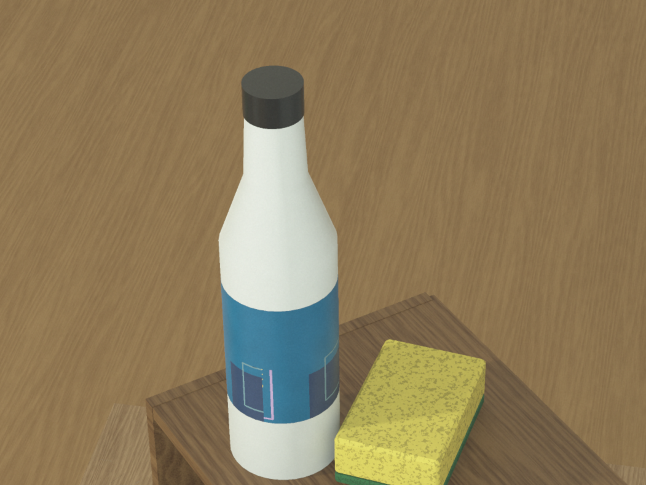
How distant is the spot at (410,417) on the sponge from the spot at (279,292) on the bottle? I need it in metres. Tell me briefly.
Roughly 0.118 m.

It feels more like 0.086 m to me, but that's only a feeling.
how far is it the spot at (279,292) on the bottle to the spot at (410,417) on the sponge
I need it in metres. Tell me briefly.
Straight line: 0.118 m.

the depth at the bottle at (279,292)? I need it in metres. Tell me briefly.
About 1.008 m from the camera.

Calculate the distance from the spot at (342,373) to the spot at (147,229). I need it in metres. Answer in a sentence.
It comes to 2.48 m.

